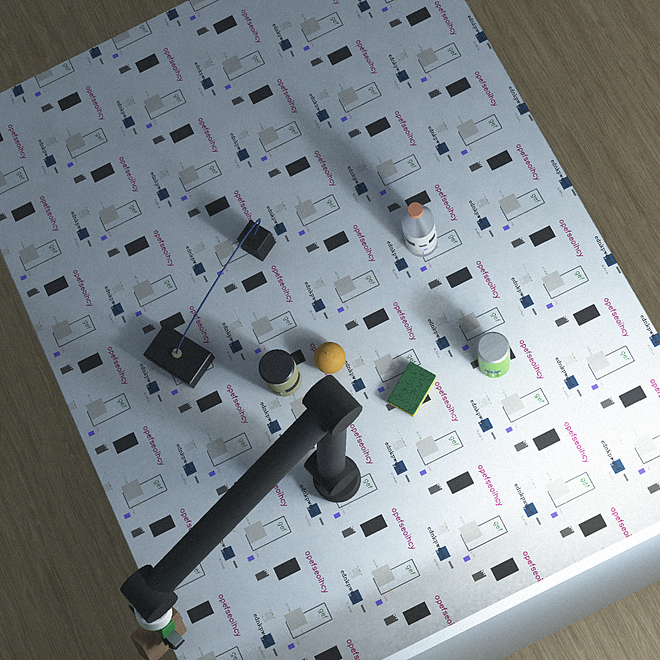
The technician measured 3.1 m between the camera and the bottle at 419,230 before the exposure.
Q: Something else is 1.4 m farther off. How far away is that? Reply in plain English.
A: Going by the figure you gave, it's 4.5 m.
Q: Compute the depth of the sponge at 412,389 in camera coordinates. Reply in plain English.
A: Depth: 3.1 m.
